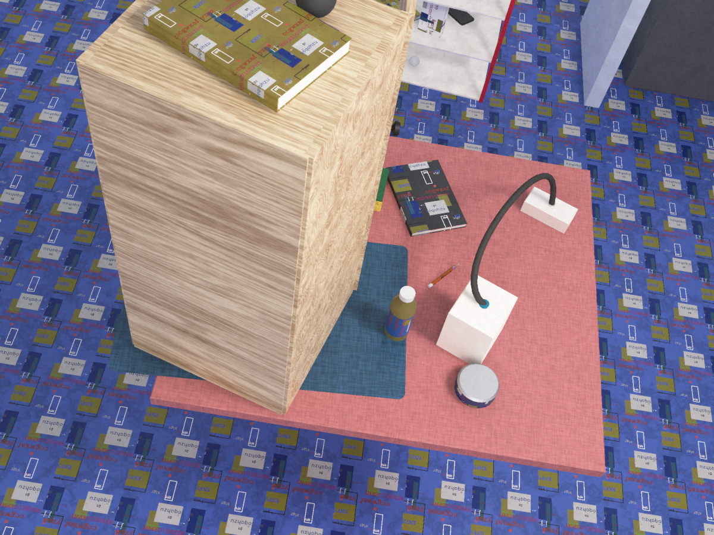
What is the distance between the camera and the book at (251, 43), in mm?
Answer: 1089 mm
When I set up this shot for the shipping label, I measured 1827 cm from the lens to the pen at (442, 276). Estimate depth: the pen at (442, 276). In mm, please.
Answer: About 1827 mm, going by the photo. Is 1827 cm a typo?
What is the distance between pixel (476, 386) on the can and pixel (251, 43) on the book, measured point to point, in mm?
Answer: 848 mm
